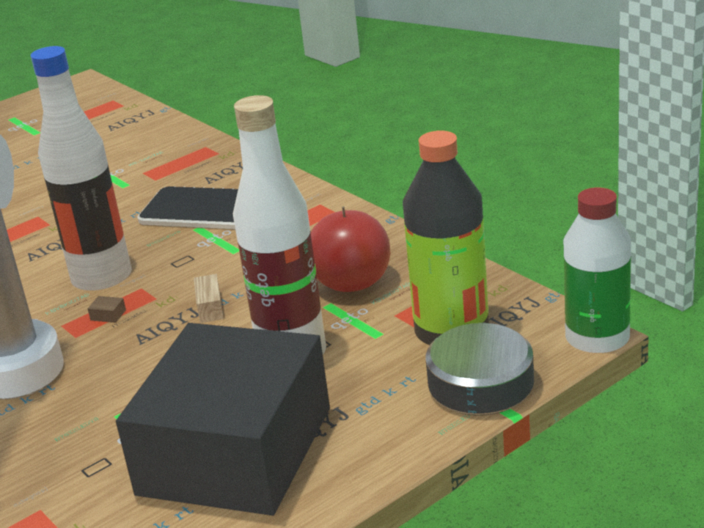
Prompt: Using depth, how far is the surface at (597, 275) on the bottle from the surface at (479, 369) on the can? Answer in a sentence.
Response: A straight line from the surface at (597, 275) on the bottle to the surface at (479, 369) on the can would be 122 mm long.

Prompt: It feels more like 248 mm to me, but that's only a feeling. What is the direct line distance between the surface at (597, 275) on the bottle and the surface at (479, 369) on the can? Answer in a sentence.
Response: The segment joining the surface at (597, 275) on the bottle and the surface at (479, 369) on the can has a length of 122 mm.

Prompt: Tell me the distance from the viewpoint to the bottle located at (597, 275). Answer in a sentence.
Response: The bottle located at (597, 275) sits 984 mm from the camera.

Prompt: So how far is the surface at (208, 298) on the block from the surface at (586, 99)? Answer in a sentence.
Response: The surface at (208, 298) on the block and the surface at (586, 99) are 2326 mm apart.

